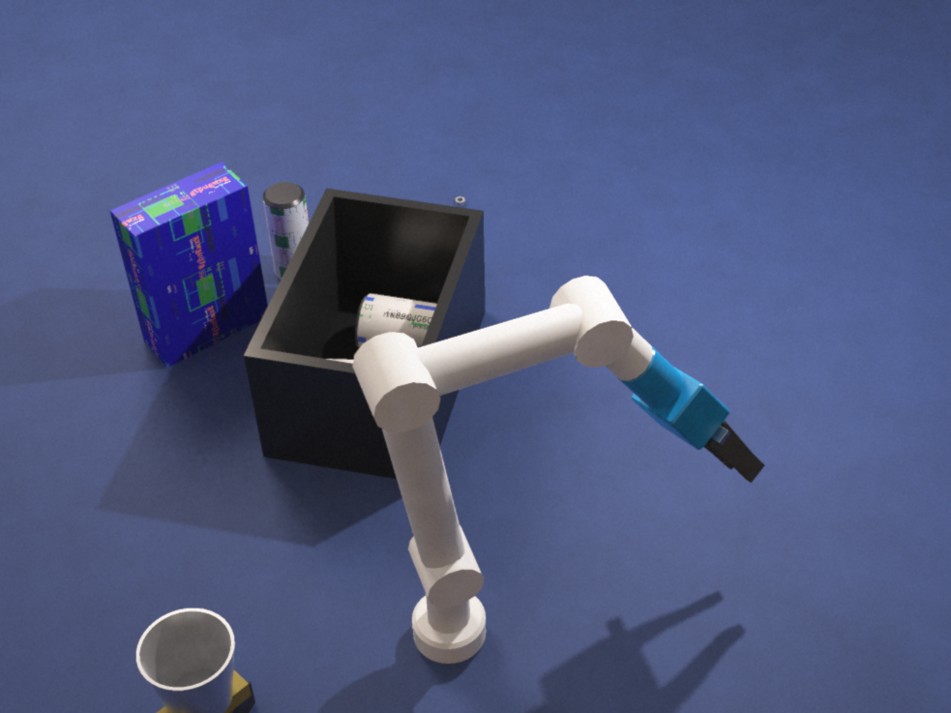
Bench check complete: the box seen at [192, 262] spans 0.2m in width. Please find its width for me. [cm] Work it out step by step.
Physical size = 20.0 cm (as stated)
There's nothing to calculate: the width is 20.0 cm.
